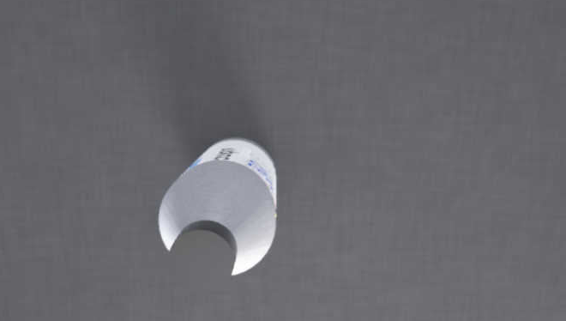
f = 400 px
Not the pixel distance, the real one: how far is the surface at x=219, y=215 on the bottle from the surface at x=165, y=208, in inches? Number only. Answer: 1.5
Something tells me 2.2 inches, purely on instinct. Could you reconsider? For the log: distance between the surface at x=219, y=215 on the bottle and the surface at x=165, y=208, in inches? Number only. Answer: 1.5
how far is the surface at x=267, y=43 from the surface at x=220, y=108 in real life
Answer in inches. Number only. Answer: 2.5
